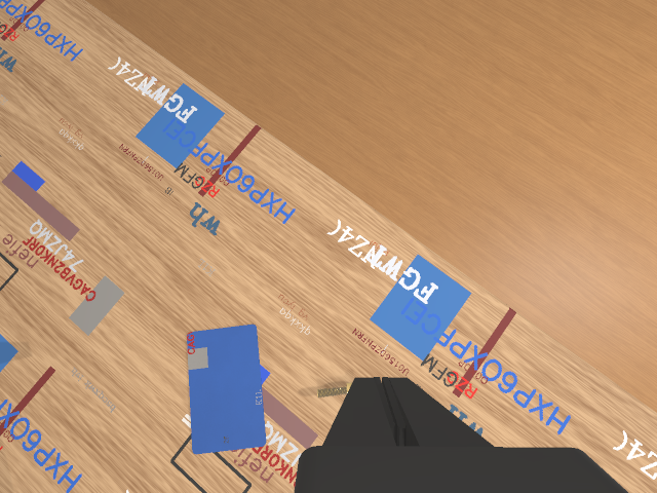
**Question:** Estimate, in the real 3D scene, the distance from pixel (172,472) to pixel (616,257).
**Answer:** 136.2 cm

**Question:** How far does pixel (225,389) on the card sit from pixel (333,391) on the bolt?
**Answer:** 8 cm

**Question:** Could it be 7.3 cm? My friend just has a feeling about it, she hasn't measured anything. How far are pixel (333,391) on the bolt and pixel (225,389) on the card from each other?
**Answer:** 8 cm

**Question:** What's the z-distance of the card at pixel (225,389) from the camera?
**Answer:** 22 cm

